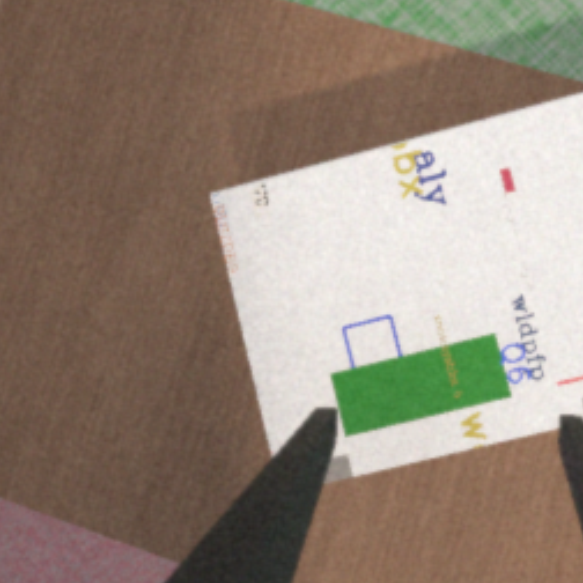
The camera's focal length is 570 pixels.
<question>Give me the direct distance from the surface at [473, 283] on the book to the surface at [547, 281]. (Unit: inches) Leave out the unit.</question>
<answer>1.1</answer>
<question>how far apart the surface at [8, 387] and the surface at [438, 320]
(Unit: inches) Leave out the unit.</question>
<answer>8.4</answer>
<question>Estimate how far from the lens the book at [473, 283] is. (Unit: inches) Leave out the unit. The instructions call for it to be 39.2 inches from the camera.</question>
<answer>8.5</answer>
